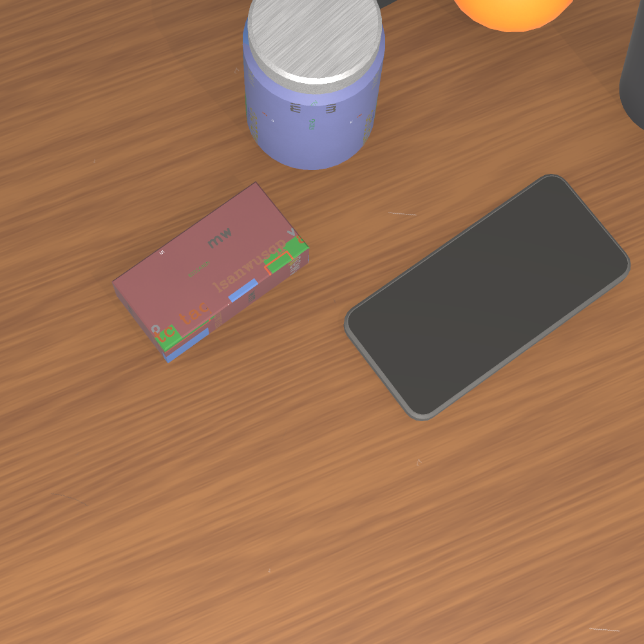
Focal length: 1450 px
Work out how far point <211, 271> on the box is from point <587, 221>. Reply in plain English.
Roughly 20.3 centimeters in a straight line.

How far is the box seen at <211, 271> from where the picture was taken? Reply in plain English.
Roughly 74.5 centimeters from the viewpoint.

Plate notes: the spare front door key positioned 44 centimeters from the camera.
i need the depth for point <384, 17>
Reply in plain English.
That's 81.9 centimeters.

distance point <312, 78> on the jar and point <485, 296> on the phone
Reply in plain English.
I get 15.6 centimeters.

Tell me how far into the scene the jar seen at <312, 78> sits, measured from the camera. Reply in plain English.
Roughly 69 centimeters.

